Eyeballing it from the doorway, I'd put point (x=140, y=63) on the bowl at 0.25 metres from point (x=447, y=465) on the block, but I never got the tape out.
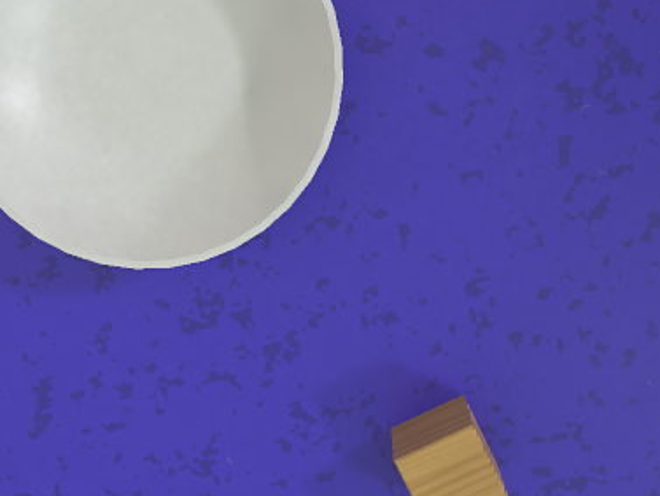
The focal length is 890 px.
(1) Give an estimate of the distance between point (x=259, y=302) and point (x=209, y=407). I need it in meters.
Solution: 0.05 metres.
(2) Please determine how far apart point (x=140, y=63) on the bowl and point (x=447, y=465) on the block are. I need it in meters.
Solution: 0.21 metres.
